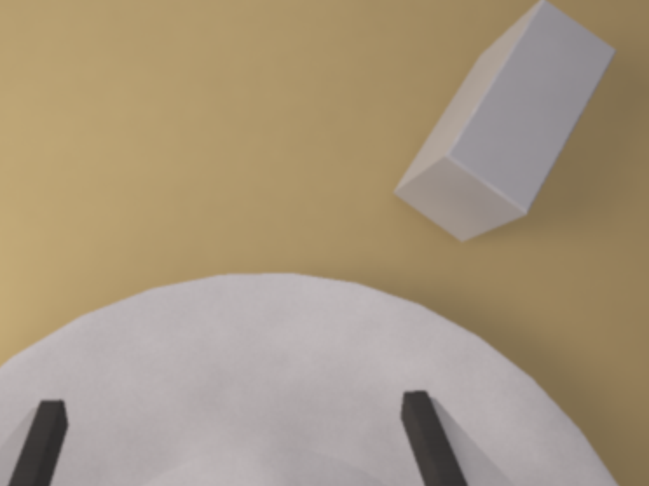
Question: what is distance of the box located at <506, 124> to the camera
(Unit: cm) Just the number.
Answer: 19.8

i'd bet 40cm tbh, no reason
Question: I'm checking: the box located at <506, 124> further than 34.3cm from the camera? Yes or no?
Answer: no

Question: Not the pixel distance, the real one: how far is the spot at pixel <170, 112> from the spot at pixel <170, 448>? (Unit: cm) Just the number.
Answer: 10.7

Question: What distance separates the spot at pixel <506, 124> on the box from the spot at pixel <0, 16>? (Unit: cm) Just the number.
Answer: 16.5

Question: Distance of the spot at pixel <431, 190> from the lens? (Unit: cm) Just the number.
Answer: 21

